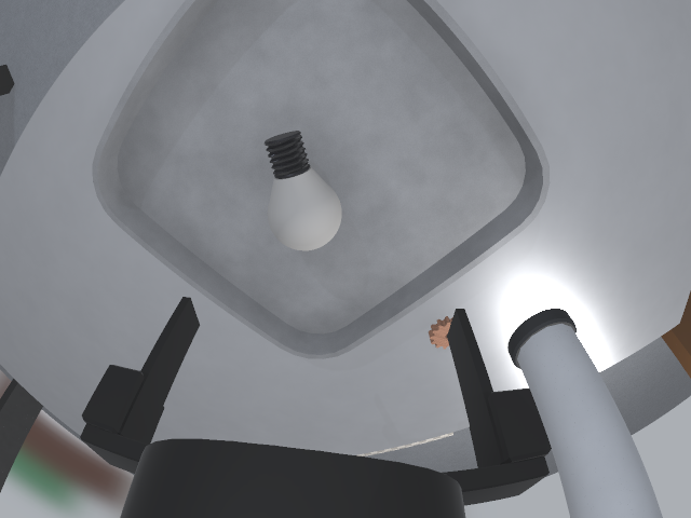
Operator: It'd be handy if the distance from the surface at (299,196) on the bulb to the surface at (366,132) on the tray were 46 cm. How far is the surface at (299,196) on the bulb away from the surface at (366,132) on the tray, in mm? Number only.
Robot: 71
